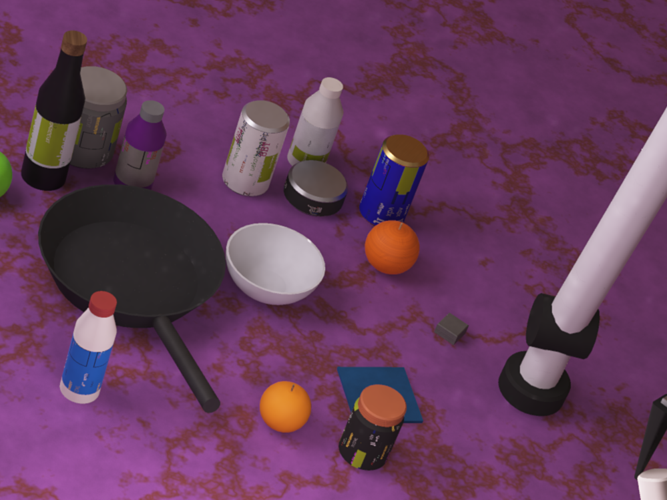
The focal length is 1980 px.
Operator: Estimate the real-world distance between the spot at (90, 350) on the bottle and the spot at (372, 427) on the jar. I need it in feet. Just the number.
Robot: 1.1
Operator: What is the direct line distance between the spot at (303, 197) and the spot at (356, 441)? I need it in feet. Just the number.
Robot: 1.5
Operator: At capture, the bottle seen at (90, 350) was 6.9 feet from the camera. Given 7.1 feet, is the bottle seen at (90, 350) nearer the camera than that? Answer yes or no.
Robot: Yes.
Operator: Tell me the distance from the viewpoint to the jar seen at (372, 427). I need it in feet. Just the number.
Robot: 7.1
